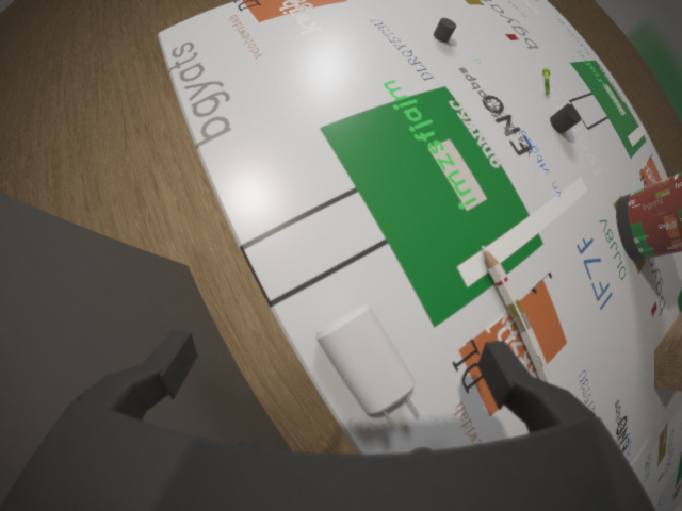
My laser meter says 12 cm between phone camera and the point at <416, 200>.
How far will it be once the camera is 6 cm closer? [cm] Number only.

6

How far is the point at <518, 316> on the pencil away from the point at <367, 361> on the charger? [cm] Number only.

7

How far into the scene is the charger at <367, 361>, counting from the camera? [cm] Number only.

9

